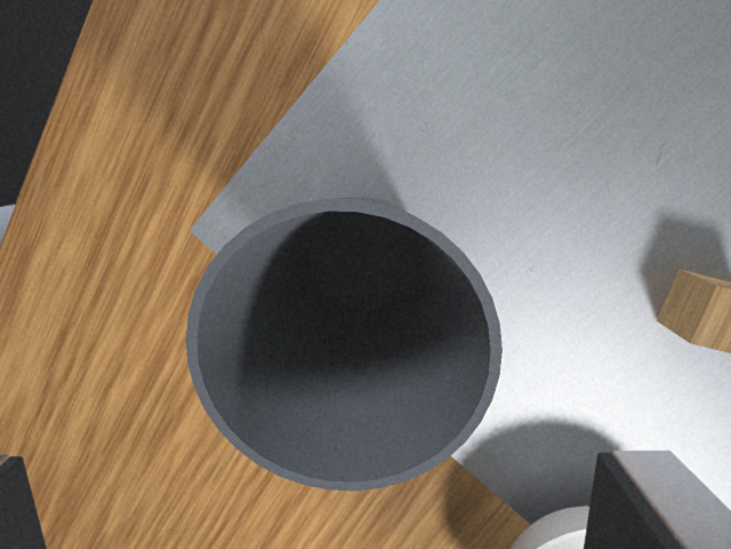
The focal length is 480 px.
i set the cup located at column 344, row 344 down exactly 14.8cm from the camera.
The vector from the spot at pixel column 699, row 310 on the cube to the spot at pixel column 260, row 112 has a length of 15.4cm.
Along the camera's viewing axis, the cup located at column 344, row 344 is 14.8cm out.
